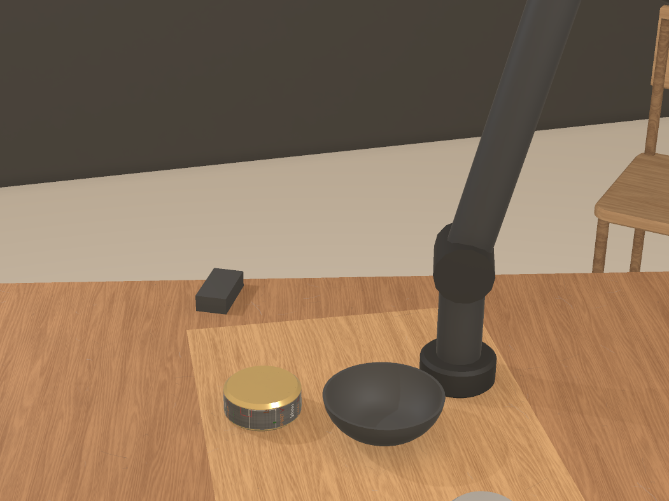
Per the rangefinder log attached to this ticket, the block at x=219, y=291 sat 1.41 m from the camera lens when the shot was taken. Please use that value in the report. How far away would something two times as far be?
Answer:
2.82 m
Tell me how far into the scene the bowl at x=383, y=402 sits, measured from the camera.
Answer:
1.24 m
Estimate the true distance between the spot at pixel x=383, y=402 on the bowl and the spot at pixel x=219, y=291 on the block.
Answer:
0.26 m
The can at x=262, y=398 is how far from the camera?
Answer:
1.2 m
